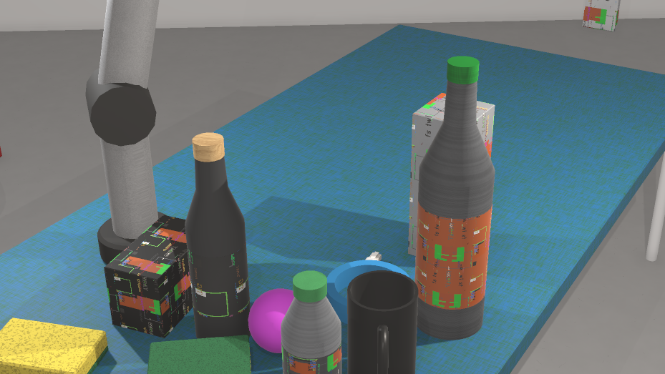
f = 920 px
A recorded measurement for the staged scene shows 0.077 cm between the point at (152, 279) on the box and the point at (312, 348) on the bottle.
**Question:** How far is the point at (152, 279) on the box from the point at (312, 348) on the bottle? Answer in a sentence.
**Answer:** About 23.2 cm, going by the photo. Is 0.077 cm a typo?

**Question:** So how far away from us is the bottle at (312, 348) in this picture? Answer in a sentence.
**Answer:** The bottle at (312, 348) sits about 80.5 cm away.

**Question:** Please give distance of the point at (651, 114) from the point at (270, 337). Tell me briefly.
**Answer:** Around 84.7 cm, point to point.

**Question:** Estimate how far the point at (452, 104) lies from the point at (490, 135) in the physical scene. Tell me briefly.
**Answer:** About 20.7 cm.

